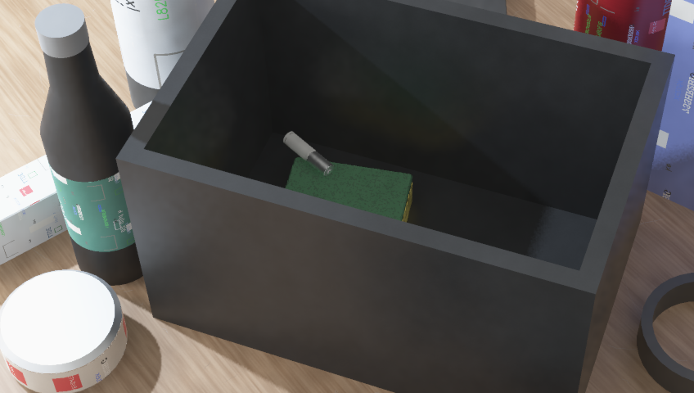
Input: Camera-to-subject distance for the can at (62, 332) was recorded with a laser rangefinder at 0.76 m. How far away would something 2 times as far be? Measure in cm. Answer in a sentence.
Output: Going by the figure you gave, it's 152 centimetres.
